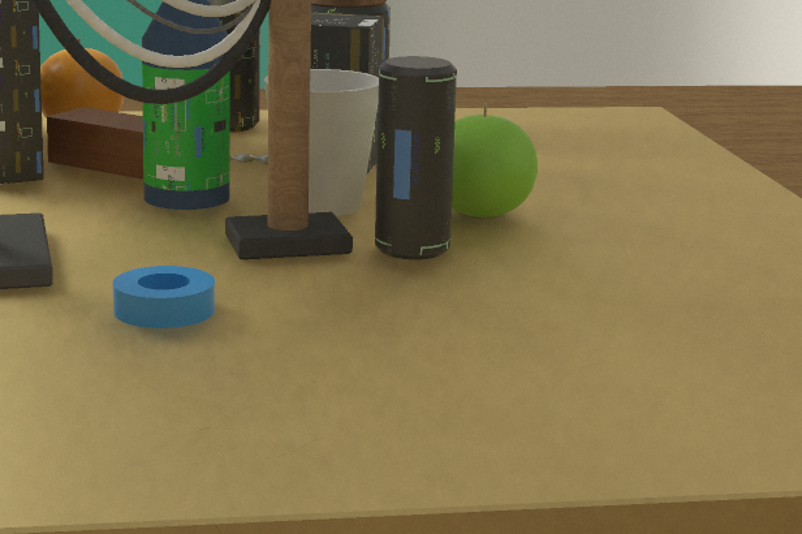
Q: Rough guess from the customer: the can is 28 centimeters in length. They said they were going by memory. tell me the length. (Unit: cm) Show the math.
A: Depth ≈ 105.6 cm
Edges: (411, 258), (418, 57)
Apparent size = √((418 − 411)² + (258 − 57)²) = 201 px
Focal length ≈ 1550 px
True size = depth × apparent size ÷ focal length = 105.6 × 201 ÷ 1550 = 13.7 cm
